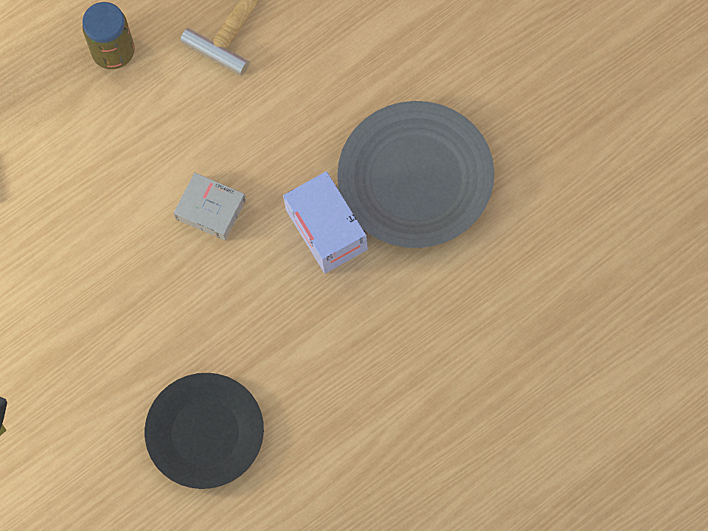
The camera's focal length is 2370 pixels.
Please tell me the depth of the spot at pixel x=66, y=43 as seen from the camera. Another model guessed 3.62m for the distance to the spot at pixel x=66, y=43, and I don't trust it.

3.69m

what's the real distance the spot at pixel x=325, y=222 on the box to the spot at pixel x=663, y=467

0.61m

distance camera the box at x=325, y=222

3.51m

